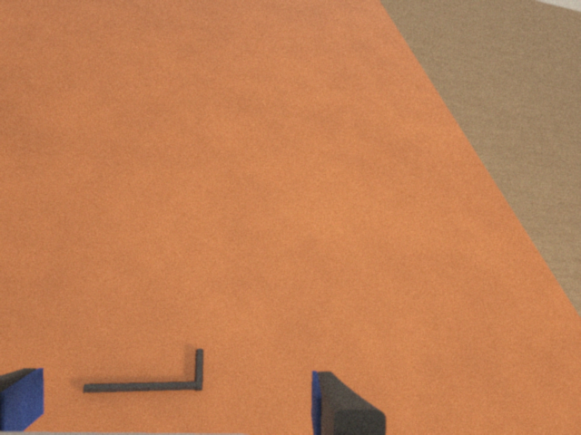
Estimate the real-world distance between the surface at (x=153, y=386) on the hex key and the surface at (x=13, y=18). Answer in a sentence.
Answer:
The vector from the surface at (x=153, y=386) on the hex key to the surface at (x=13, y=18) has a length of 43.7 centimeters.
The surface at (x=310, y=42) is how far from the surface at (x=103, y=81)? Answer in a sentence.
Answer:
The straight-line distance between the surface at (x=103, y=81) and the surface at (x=310, y=42) is 29.8 centimeters.
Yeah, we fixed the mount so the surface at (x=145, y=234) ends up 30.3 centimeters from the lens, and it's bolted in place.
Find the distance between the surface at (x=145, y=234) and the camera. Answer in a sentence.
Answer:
The surface at (x=145, y=234) sits 30.3 centimeters from the camera.
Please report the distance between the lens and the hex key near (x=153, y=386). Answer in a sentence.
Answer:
The hex key near (x=153, y=386) has a depth from the camera of 23.1 centimeters.
